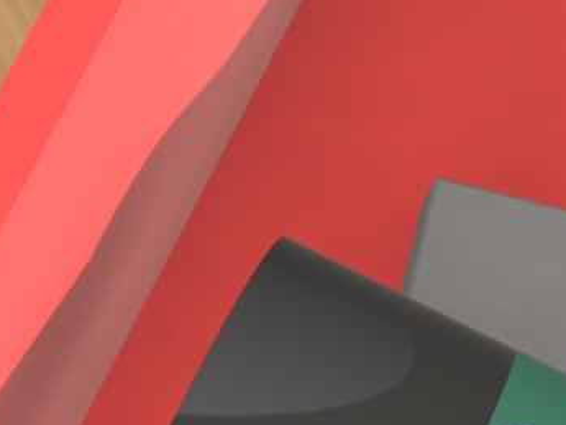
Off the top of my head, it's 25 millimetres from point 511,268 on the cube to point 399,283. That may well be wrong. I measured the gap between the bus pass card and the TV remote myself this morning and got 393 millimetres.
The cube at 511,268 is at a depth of 343 millimetres.
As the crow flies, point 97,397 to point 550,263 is 97 millimetres.
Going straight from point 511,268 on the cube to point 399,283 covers 39 millimetres.
